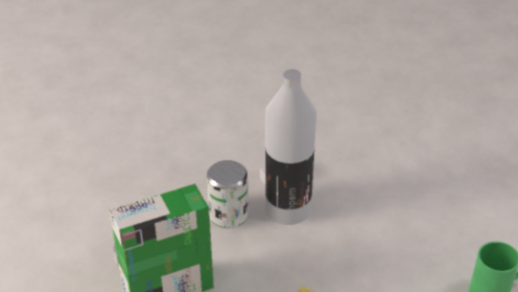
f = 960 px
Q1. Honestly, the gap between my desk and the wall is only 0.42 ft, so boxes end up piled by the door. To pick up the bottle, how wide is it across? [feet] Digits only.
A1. 0.3

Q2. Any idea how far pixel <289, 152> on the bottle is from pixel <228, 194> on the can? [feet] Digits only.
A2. 0.5

